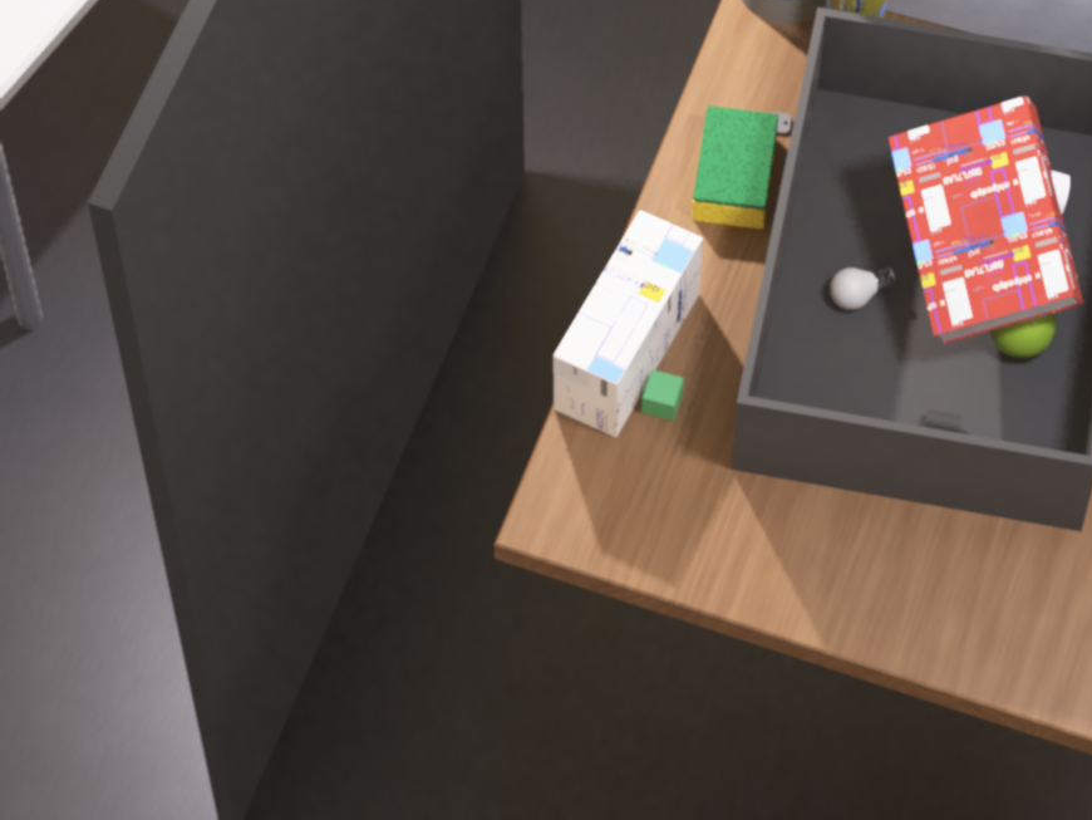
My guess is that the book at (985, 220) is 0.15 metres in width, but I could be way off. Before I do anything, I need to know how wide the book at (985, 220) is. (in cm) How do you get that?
Depth ≈ 325.0 cm
Edges: (912, 237), (1058, 202)
Size in pixels = √((1058 − 912)² + (237 − 202)²) = 150 px
Focal length ≈ 3860 px
Physical size = depth × size in pixels ÷ focal length = 325.0 × 150 ÷ 3860 = 12.6 cm
